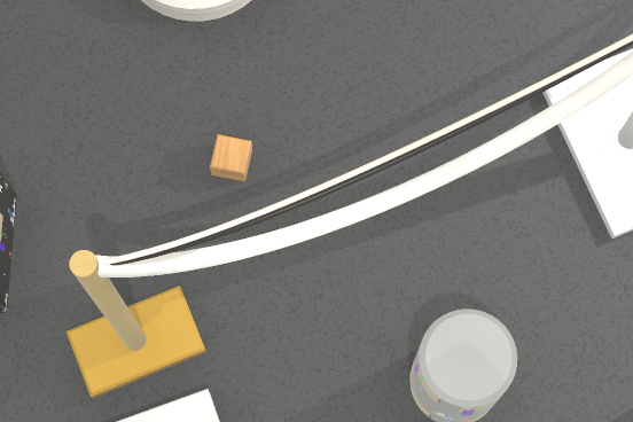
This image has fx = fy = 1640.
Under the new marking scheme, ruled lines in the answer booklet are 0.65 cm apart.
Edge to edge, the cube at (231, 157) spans 2.8 cm.
